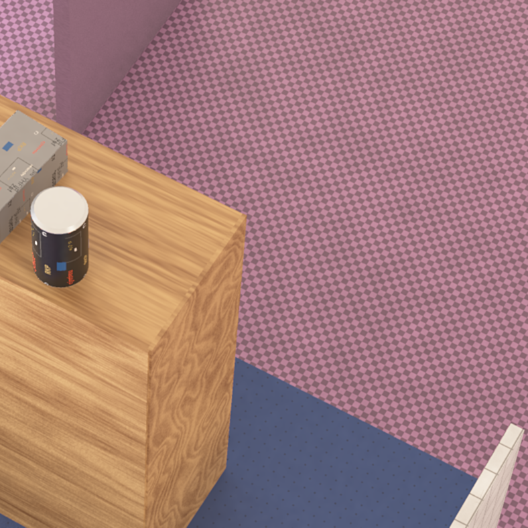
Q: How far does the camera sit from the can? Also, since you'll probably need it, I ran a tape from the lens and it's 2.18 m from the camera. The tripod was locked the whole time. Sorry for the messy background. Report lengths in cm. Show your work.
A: Depth ≈ 218.0 cm (given)
There's nothing to calculate: the depth is 218.0 cm.
